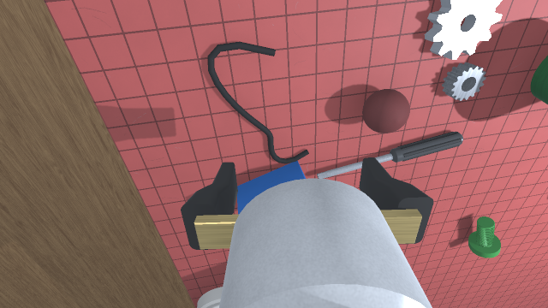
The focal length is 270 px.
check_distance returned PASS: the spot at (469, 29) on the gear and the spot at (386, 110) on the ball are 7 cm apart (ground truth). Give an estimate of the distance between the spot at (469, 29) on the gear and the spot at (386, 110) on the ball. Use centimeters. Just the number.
7
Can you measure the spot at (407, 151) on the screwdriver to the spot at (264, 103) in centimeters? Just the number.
11.9
